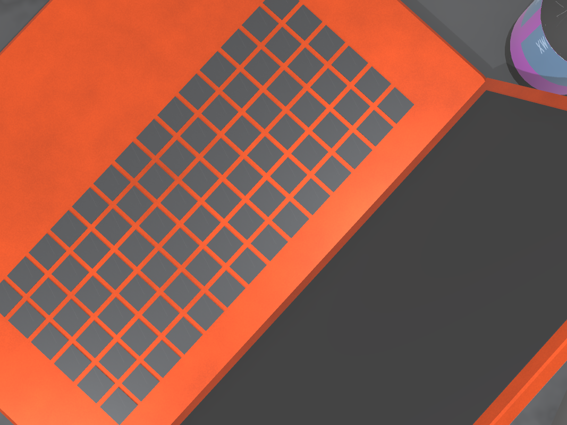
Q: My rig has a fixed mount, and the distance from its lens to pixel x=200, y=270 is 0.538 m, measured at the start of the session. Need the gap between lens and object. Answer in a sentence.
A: I'll go with the given 0.538 m.
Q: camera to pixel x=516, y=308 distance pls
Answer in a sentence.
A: The camera is 0.409 m from pixel x=516, y=308.
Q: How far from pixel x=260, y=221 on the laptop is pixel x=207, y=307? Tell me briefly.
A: Straight line: 0.051 m.
